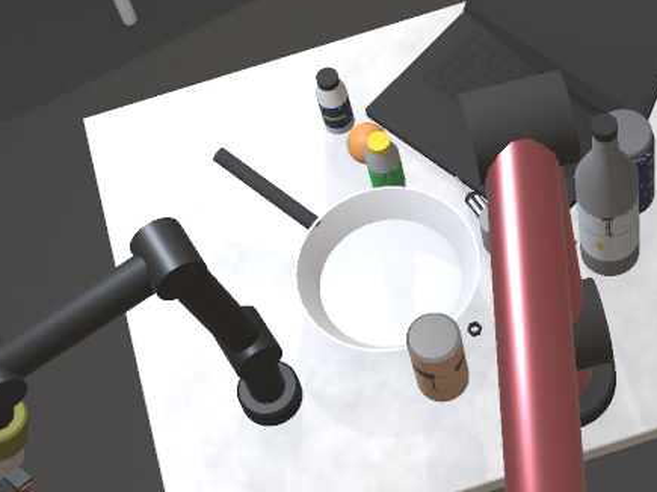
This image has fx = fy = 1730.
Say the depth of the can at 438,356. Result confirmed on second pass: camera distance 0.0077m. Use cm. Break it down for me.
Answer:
0.0077m can't be right, so I'll go by the picture.
Actual size ≈ 6.3 cm
Edges: (413, 363), (464, 350)
Size in pixels = √((464 − 413)² + (363 − 350)²) = 53 px
Distance from the camera = focal length × actual size / size in pixels = 1730 × 6.3 / 53 = 205.6 cm
